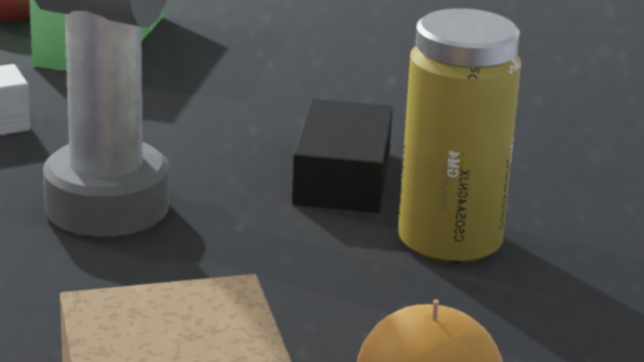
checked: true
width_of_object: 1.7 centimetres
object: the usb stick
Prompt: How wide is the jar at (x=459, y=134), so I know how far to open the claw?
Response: 6.2 centimetres

